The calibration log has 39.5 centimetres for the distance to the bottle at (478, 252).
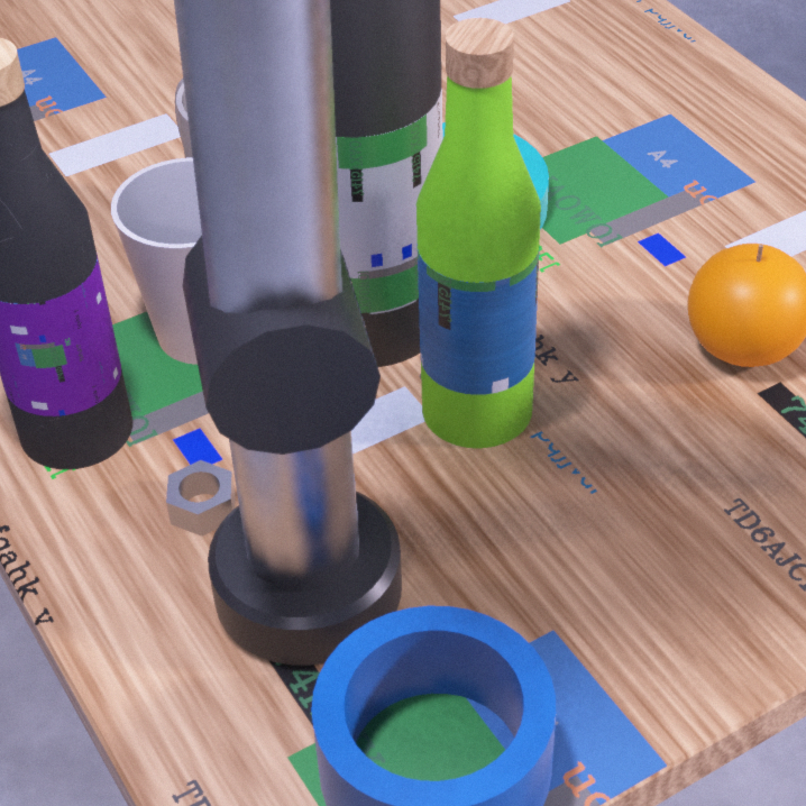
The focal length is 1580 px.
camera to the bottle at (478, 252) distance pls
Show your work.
Distance = 39.5 cm, as given
There's nothing to calculate: the depth is 39.5 cm.
